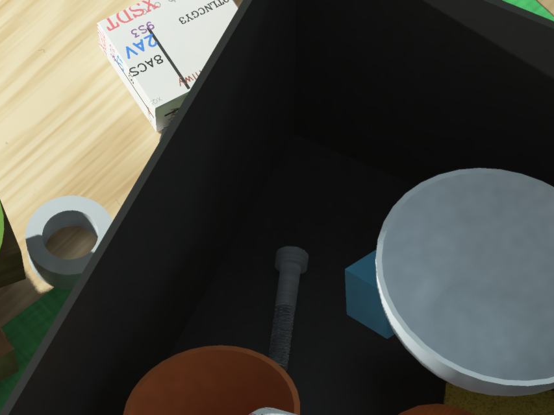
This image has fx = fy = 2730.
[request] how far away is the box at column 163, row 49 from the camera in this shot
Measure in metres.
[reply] 1.6
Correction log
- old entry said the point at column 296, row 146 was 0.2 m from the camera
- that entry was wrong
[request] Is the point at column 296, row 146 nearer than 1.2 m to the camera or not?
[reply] nope
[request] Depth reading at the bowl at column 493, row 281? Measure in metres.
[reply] 1.4
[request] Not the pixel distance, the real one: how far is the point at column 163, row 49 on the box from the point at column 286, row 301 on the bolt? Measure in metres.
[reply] 0.2
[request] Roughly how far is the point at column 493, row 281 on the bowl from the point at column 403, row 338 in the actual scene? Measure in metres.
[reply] 0.1
